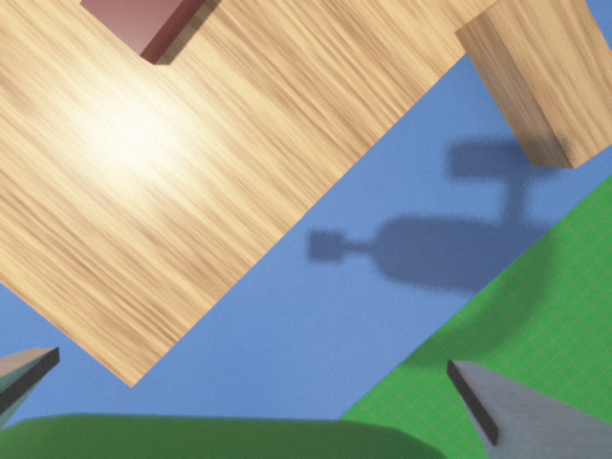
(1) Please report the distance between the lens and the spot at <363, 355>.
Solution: That's 33.9 cm.
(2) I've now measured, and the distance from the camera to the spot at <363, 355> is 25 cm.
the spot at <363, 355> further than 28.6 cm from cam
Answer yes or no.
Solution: No.
